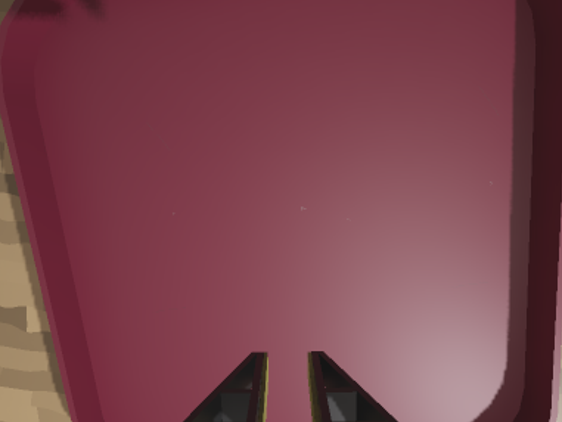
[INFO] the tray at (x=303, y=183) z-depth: 26 cm
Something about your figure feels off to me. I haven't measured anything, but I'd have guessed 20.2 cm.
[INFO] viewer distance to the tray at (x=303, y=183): 26 cm
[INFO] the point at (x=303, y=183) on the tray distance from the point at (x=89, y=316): 15.5 cm
